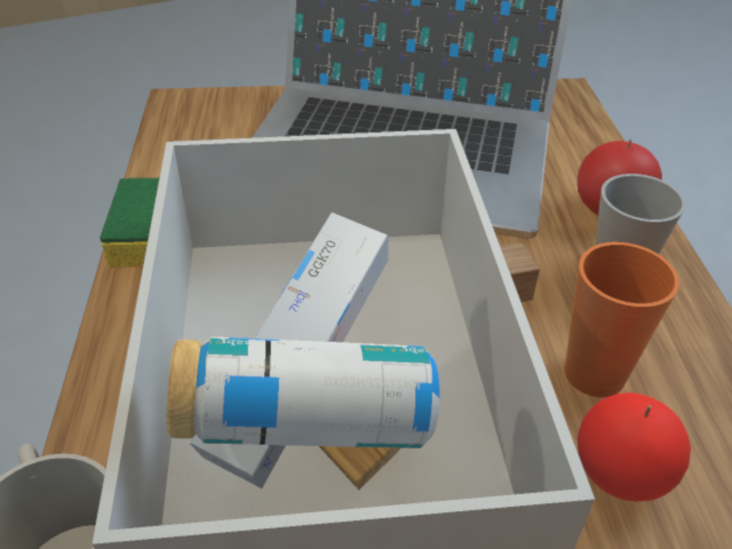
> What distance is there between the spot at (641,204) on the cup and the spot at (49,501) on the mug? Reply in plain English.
They're about 22 inches apart.
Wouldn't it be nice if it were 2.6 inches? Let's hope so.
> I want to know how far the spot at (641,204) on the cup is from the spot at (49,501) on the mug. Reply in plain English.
Somewhere around 22 inches.
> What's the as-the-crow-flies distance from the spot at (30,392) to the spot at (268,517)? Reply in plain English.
The distance is about 58.6 inches.
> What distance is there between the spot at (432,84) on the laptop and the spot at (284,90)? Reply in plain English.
My estimate is 7.5 inches.
